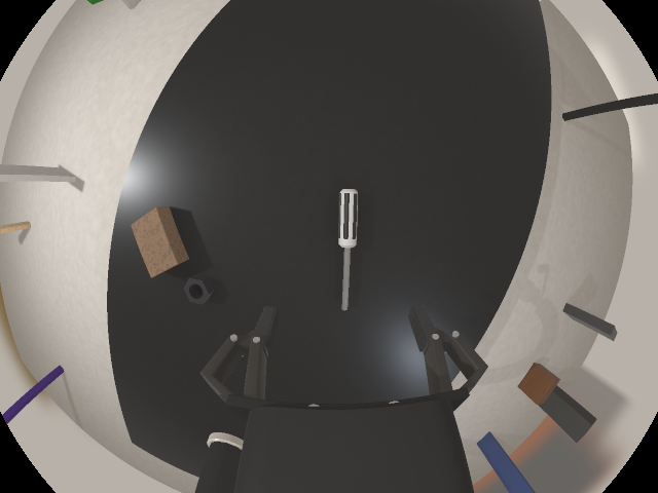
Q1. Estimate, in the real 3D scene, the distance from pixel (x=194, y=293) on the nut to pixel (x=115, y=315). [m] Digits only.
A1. 0.2

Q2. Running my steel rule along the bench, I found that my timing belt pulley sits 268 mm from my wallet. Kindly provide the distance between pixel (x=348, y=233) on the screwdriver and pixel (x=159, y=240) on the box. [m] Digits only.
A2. 0.22

